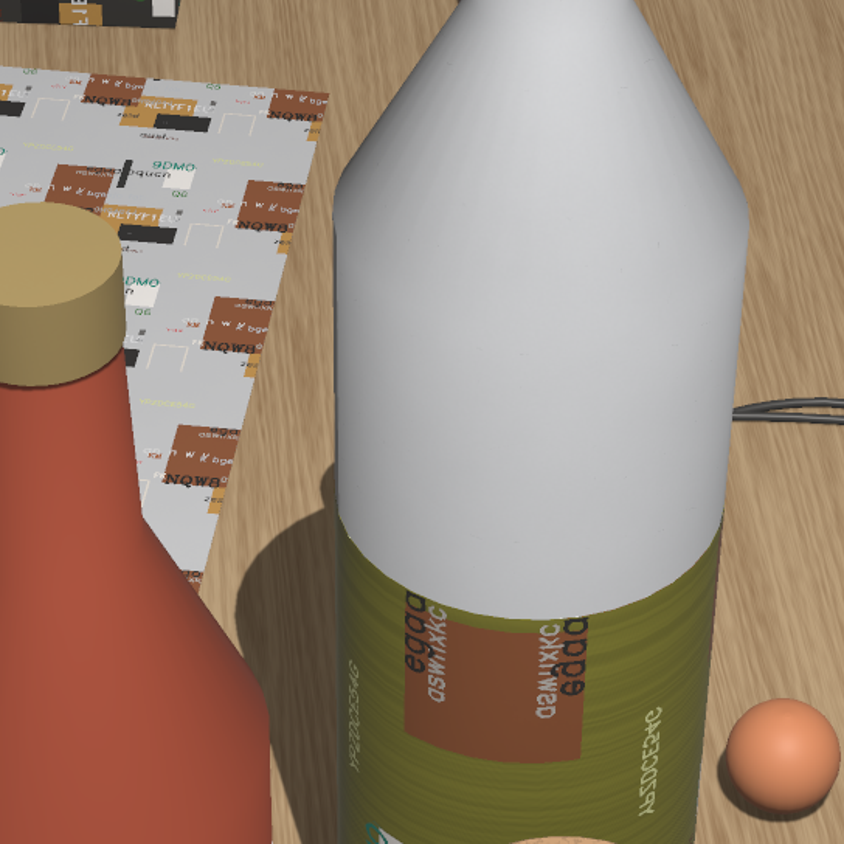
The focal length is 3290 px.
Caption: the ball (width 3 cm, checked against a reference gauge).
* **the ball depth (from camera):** 86.6 cm
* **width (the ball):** 3 cm
